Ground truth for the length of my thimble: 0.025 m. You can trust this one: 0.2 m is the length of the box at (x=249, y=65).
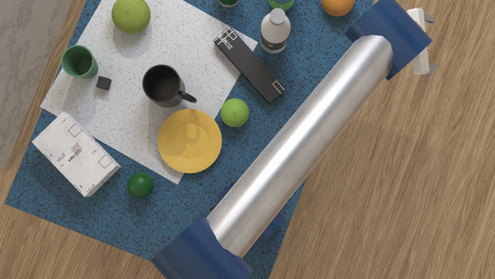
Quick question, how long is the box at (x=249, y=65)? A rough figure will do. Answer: 0.2 m
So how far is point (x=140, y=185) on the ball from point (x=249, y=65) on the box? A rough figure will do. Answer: 0.4 m
